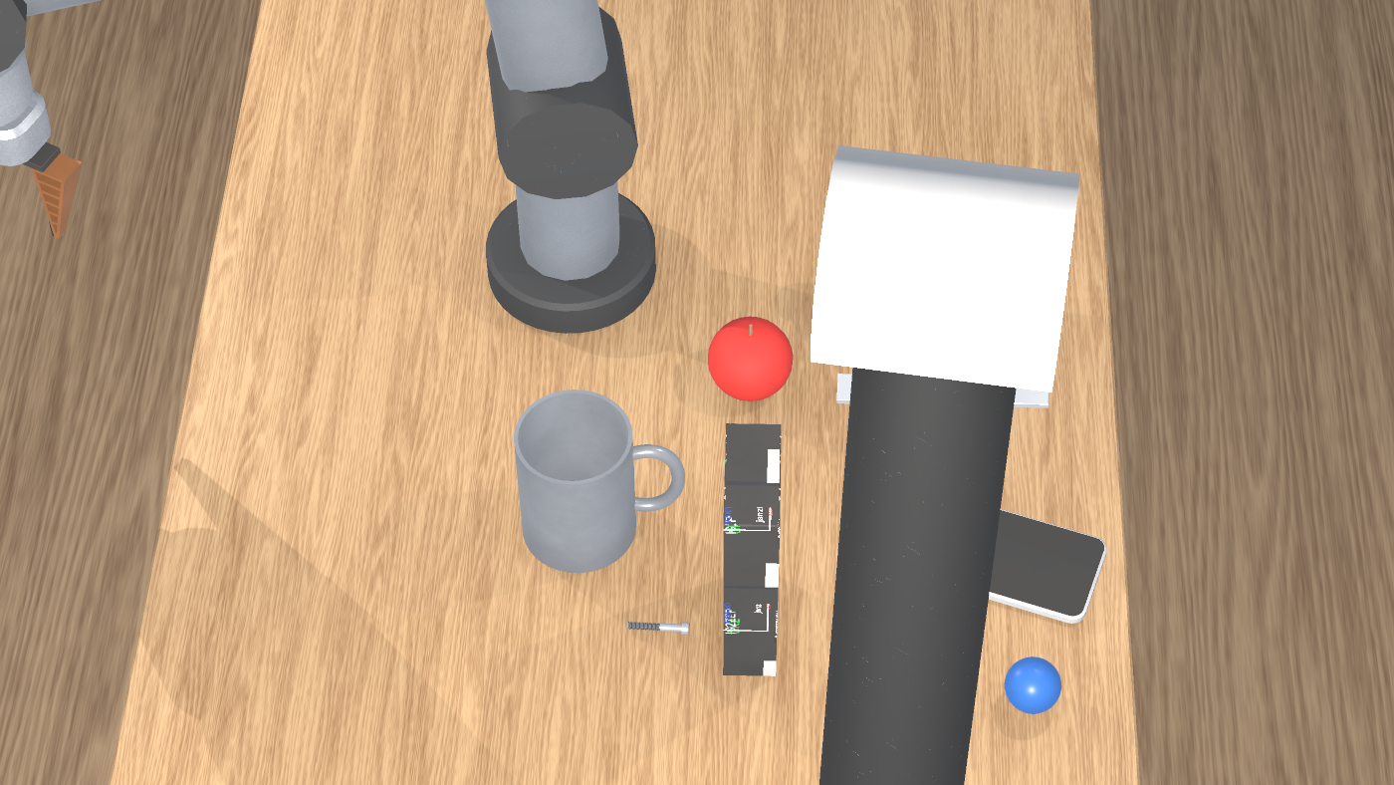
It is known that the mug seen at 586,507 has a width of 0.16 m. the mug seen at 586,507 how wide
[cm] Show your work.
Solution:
Physical size = 16.0 cm, as given
There's nothing to calculate: the width is 16.0 cm.
